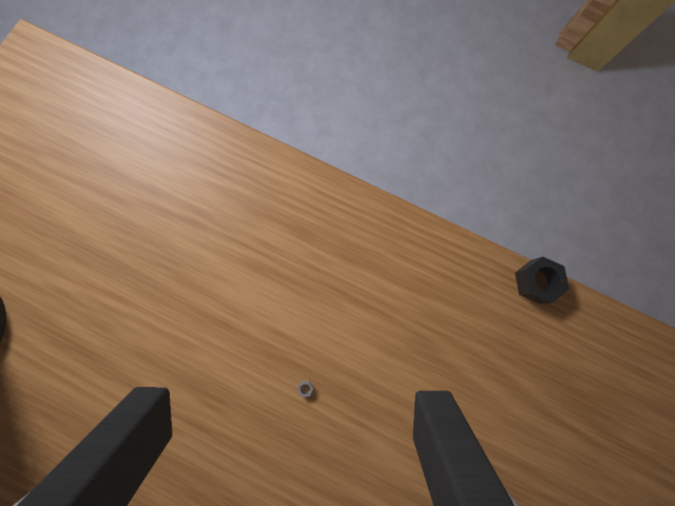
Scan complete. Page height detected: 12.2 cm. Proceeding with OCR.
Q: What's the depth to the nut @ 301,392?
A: Approx. 33.4 cm.
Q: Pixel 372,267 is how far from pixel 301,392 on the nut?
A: Approx. 13.5 cm.
